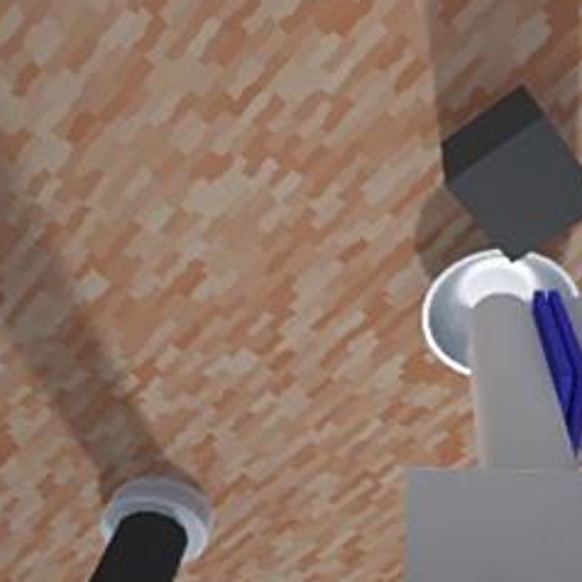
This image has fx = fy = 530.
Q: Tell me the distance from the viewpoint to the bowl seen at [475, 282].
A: ~366 millimetres
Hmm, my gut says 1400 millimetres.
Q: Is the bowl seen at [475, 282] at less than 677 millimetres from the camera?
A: yes
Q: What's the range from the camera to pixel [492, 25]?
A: ~265 millimetres
